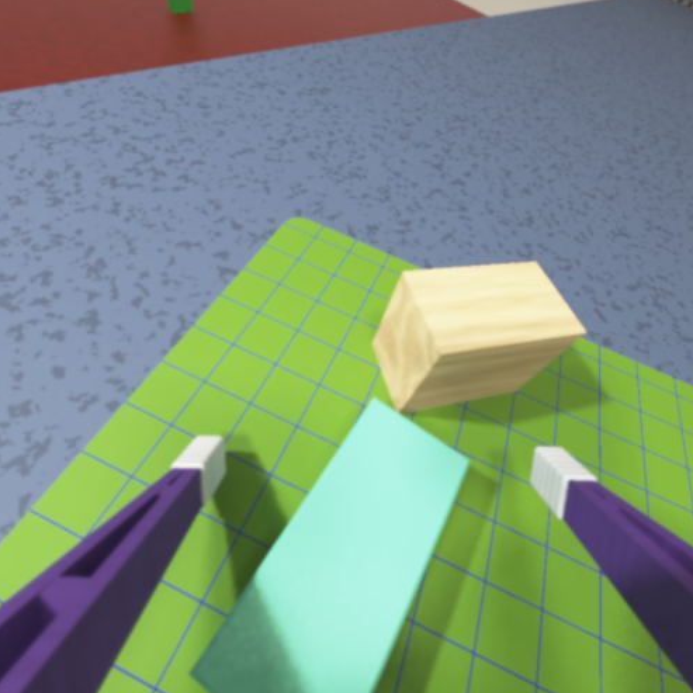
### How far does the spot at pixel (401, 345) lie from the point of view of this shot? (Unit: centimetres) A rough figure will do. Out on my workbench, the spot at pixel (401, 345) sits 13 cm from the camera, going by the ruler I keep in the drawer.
13

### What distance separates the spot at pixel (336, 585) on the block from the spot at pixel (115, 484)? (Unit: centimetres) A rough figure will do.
7

